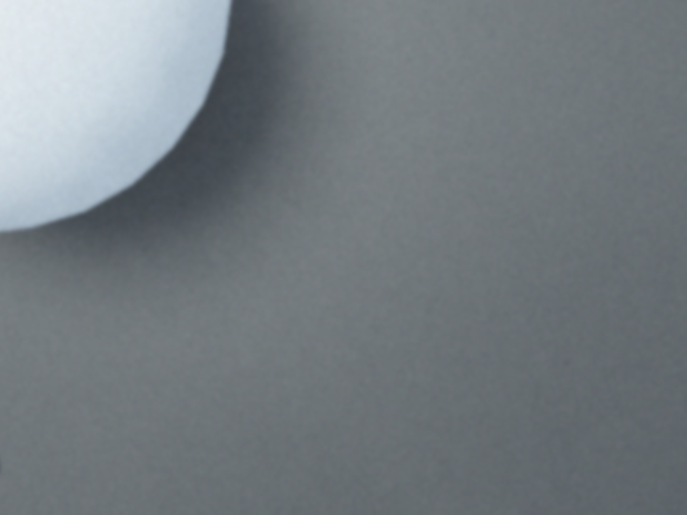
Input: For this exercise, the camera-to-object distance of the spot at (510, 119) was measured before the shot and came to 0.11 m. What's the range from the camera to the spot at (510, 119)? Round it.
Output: 0.11 m
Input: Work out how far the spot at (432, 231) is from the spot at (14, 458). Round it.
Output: 0.05 m
